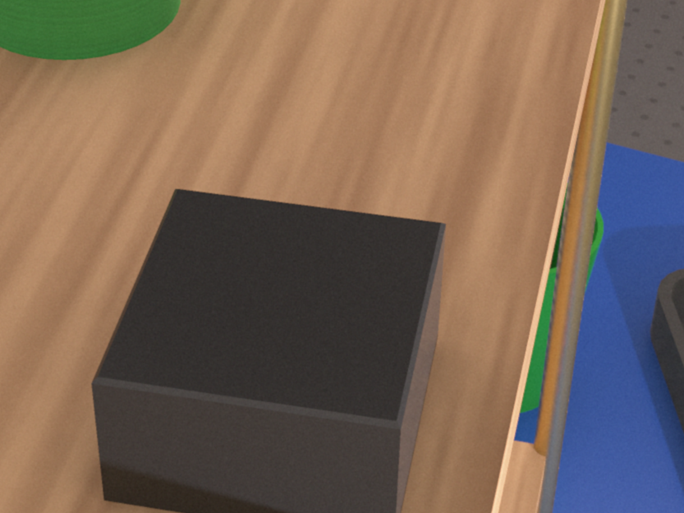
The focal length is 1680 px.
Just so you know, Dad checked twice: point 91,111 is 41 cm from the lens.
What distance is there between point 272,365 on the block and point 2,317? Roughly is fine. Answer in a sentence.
Going straight from point 272,365 on the block to point 2,317 covers 8 cm.
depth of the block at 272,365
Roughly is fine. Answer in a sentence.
Measured from the camera, the block at 272,365 is 30 cm away.
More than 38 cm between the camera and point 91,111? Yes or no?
yes
